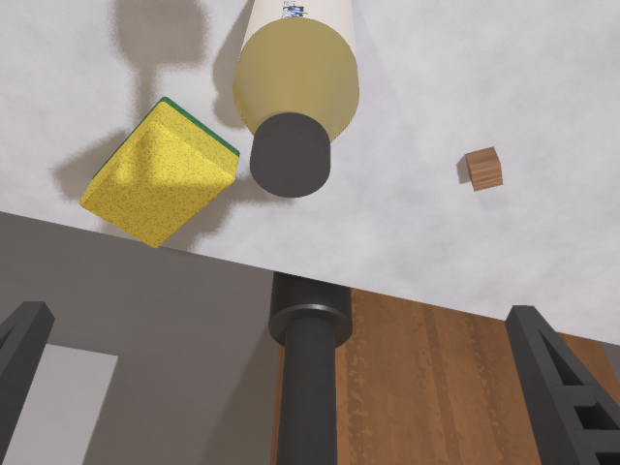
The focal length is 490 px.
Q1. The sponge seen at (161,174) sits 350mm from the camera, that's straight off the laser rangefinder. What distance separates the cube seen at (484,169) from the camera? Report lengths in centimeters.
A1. 35.6

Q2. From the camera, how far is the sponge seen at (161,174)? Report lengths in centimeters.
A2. 35

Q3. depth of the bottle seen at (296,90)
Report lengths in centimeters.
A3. 18.5

